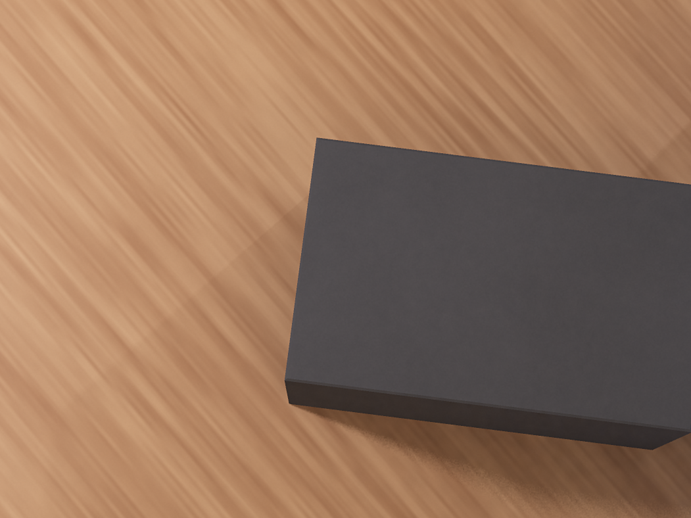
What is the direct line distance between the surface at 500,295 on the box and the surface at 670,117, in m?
They're about 0.138 meters apart.
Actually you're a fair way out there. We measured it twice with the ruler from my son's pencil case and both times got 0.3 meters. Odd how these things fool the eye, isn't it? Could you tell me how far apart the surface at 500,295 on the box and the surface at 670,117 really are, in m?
That's given as 0.3 meters.
